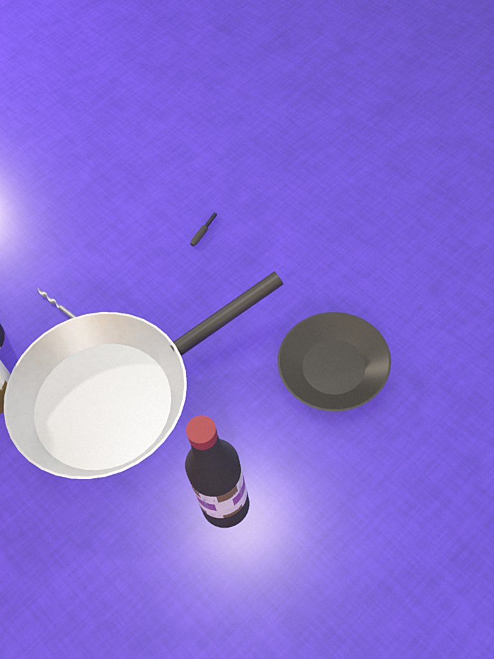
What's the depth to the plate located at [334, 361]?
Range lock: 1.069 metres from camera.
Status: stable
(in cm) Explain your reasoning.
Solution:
Depth = 106.9 cm (as stated)
No estimate is needed, so the answer is 106.9 cm.
